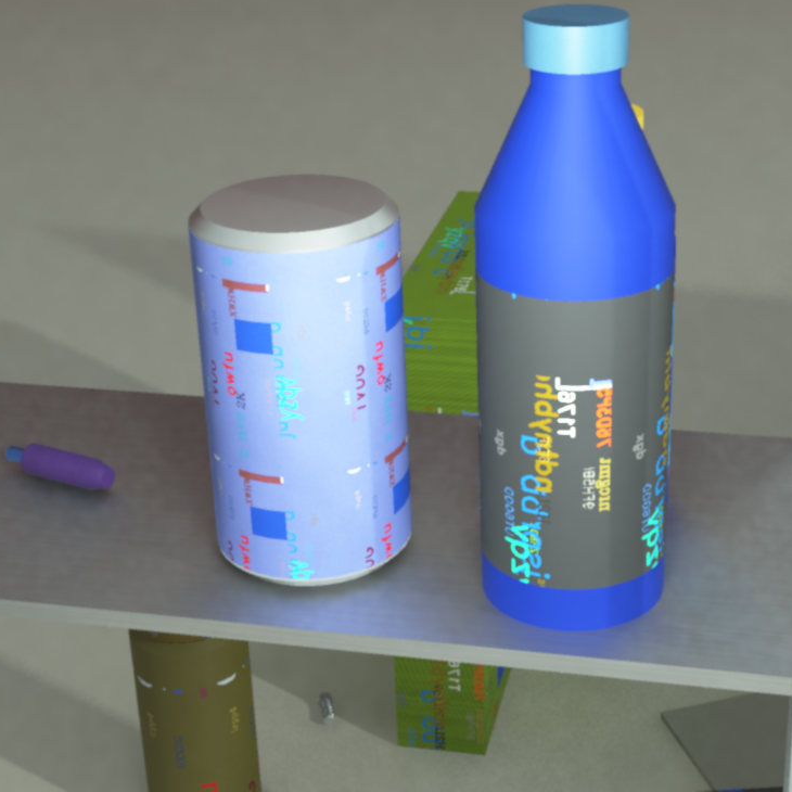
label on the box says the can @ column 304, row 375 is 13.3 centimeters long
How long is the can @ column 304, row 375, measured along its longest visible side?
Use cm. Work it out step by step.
Real span = 13.3 cm (your figure)
No estimate is needed, so the answer is 13.3 cm.
